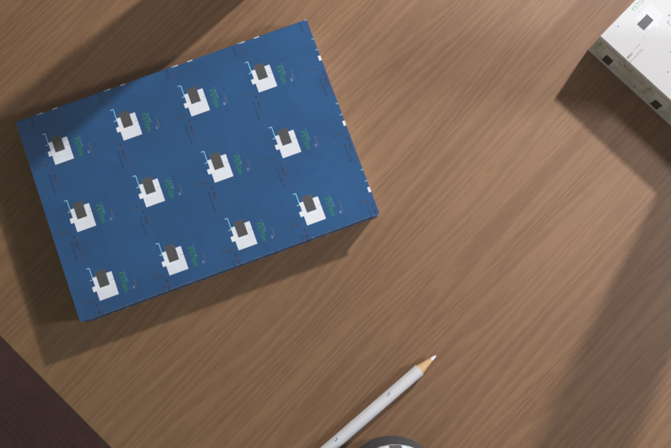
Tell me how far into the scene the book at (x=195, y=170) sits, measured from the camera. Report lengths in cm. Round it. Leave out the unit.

58

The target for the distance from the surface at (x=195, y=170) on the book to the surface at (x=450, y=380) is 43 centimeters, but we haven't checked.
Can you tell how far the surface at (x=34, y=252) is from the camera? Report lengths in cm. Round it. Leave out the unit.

59

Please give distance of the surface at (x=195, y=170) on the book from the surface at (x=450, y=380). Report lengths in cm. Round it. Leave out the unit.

25

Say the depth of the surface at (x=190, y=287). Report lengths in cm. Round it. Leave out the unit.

59

